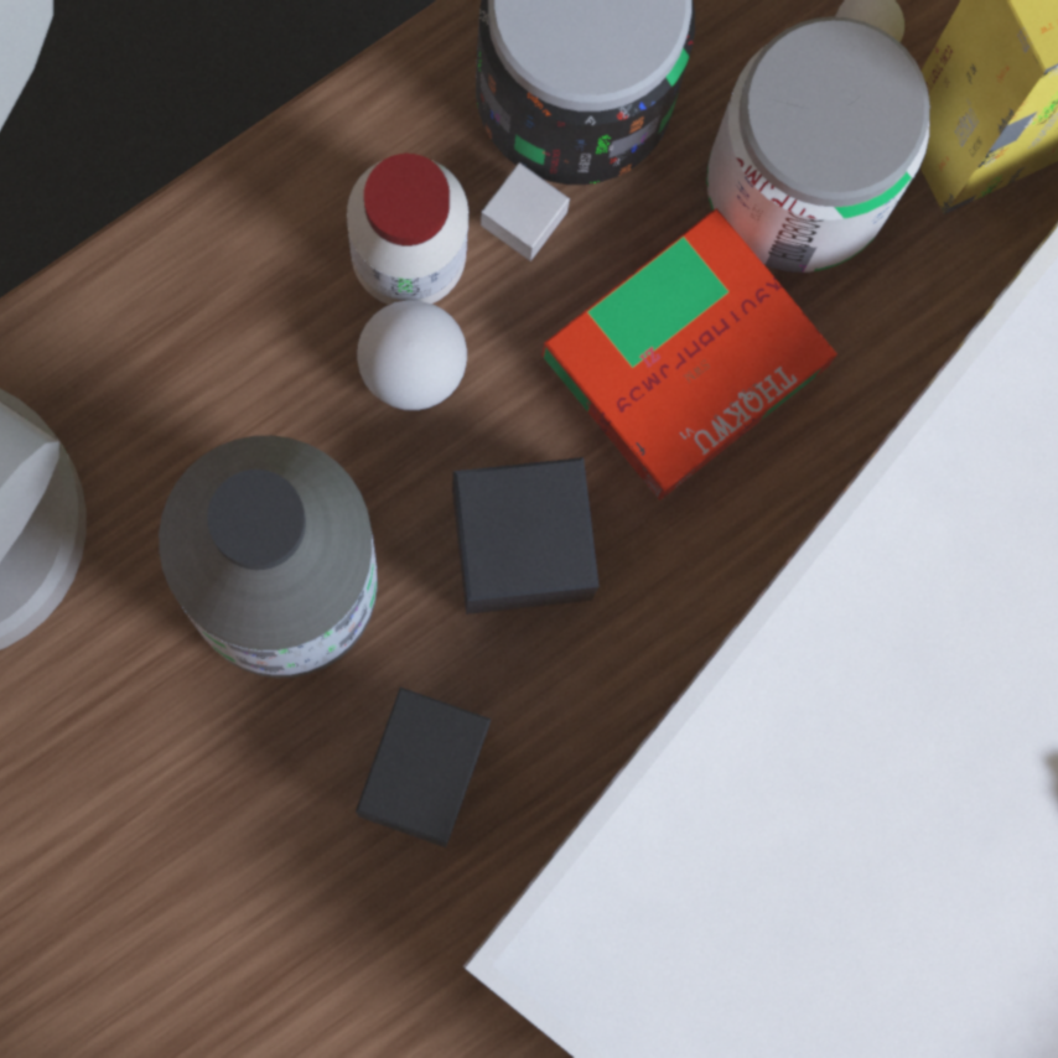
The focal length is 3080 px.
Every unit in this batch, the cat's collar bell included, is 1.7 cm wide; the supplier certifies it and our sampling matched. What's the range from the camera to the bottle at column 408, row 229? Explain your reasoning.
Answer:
Physical size ≈ 4.1 cm
Endpoints: (348, 229), (466, 229)
Apparent size = 466 − 348 = 118 px
Depth = focal length × physical size / apparent size = 3080 × 4.1 / 118 = 107.0 cm
